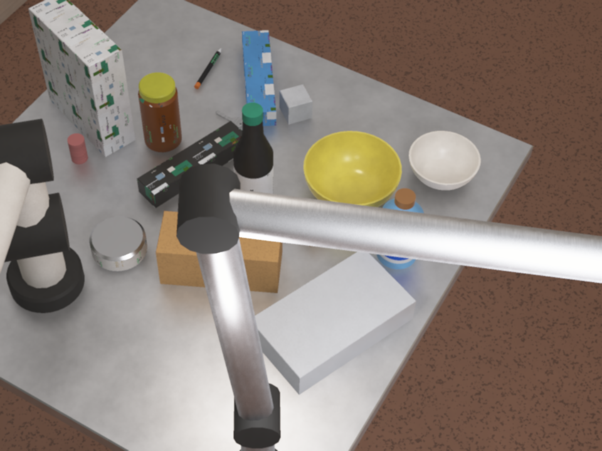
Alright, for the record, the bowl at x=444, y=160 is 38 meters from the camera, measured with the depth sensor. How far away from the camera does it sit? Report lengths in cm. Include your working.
38 meters can't be right, so I'll go by the picture.
Real size: about 11.3 cm
Endpoints: (409, 160), (480, 160)
Size in the image = 480 - 409 = 71 px
Focal length: about 1080 px
Depth = focal length * real size / size in the image = 1080 * 11.3 / 71 = 171.9 cm
